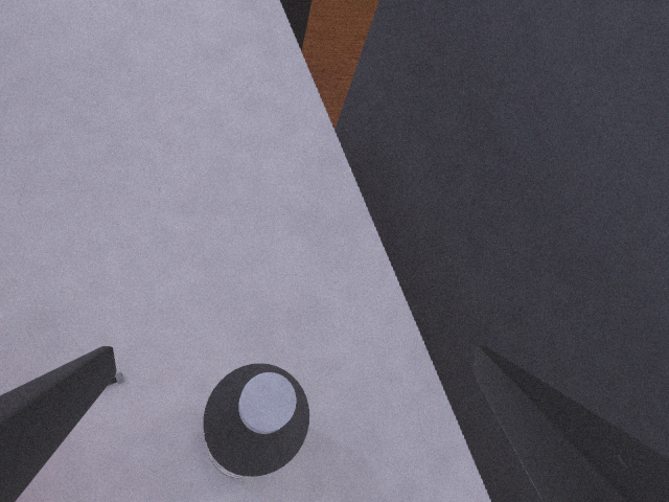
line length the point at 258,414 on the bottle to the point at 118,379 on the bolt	220 mm
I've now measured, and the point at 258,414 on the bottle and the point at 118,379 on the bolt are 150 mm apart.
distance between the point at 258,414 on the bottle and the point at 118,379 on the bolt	150 mm
